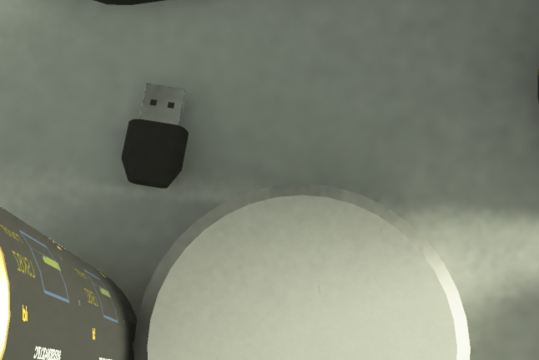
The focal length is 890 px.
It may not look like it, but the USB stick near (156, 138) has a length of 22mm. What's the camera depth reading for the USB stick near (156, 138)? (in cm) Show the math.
True size = 2.2 cm (your figure)
Endpoints: (147, 185), (166, 86)
Size in the image = √((166 - 147)² + (185 - 86)²) = 101 px
Depth = focal length · true size / size in the image = 890 · 2.2 / 101 = 19.4 cm
